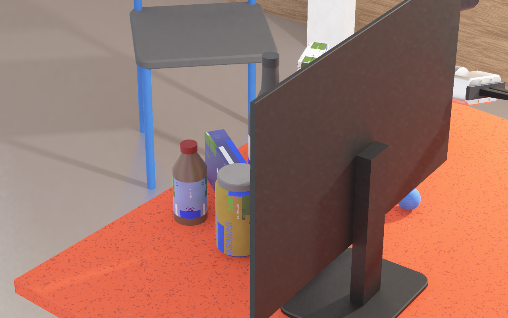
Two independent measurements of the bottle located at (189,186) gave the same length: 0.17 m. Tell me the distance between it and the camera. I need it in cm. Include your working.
Physical span = 17.0 cm (as stated)
Endpoints: (188, 139), (191, 225)
Span in pixels = sqrt((191 - 188)**2 + (225 - 139)**2) = 86 px
Focal length ~ 1280 px
Distance from the camera = focal length * physical span / span in pixels = 1280 * 17.0 / 86 = 253.0 cm
